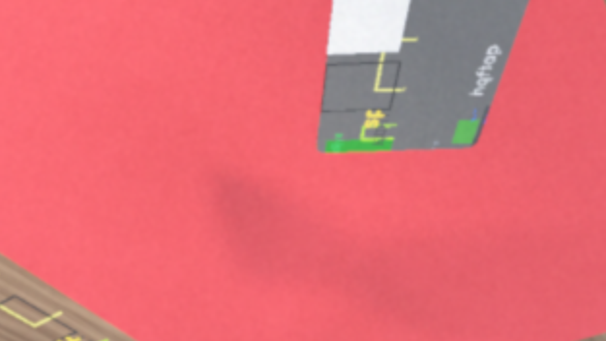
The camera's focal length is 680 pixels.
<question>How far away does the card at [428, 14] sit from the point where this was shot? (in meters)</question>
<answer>0.207 metres</answer>
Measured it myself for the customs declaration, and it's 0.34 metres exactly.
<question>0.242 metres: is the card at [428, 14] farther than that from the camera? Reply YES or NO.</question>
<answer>YES</answer>
